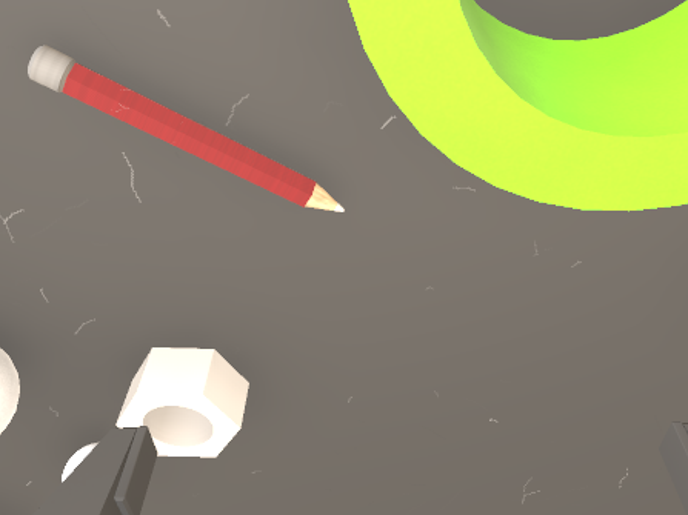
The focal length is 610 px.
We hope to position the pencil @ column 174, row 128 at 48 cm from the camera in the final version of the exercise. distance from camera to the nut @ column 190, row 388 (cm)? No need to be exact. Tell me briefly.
Looks like 21 cm.
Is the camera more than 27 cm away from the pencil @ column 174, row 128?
No
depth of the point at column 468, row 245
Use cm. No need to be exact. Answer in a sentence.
It's roughly 19 cm from the lens.
